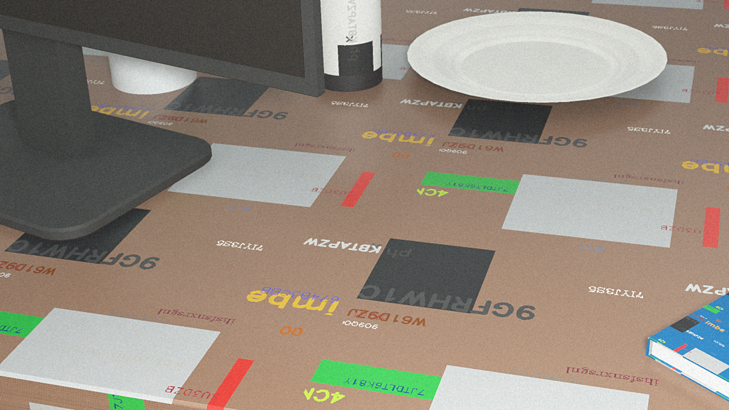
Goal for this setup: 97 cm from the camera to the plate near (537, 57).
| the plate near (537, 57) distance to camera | 107.1 cm. |
